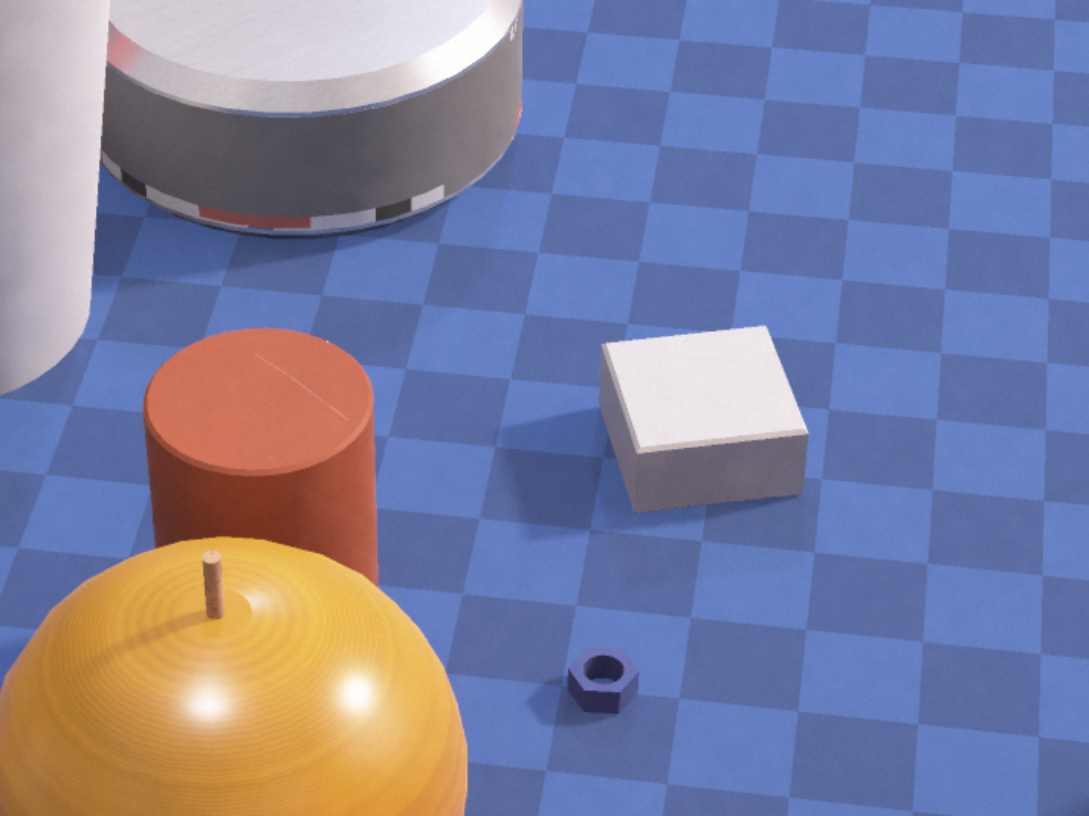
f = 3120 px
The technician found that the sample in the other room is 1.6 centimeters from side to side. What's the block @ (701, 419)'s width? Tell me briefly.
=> 3.2 centimeters, roughly.
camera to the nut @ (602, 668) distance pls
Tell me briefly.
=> Roughly 49.3 centimeters.
